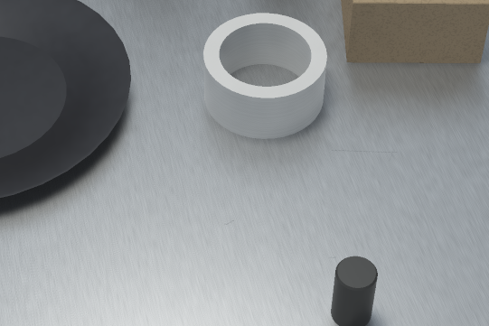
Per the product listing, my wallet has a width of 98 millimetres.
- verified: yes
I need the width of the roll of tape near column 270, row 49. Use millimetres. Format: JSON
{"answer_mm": 97}

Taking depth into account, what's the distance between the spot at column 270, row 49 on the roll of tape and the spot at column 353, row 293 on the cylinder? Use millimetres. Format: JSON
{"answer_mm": 279}

